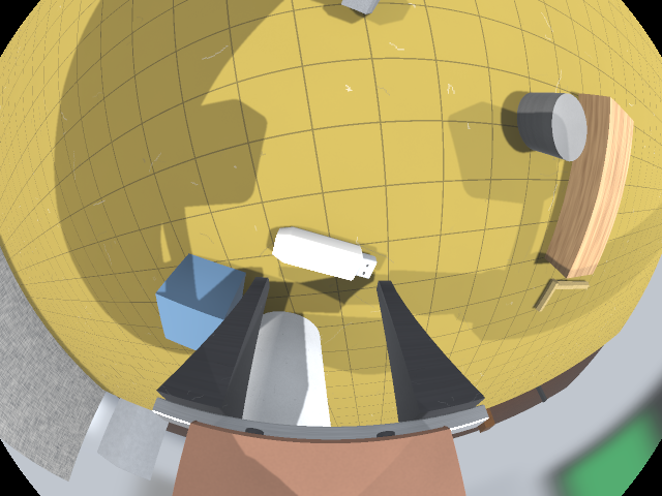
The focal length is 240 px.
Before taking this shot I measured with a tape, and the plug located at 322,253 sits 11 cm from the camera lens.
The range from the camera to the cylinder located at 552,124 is 6 cm.
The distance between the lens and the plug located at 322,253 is 11 cm.
